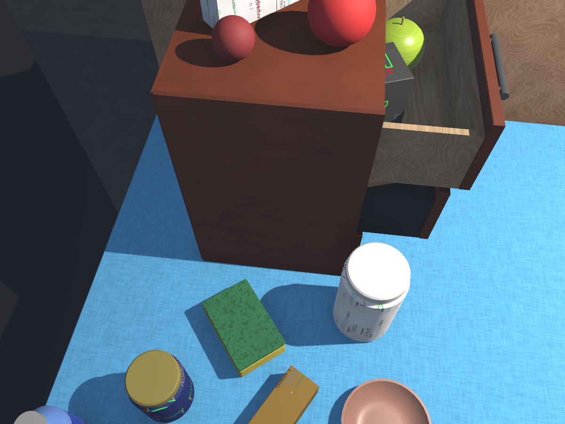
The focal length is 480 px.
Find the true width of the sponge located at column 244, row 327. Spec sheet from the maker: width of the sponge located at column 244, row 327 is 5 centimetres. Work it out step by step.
Real span = 5.0 cm (from the question)
No estimate is needed, so the answer is 5.0 cm.
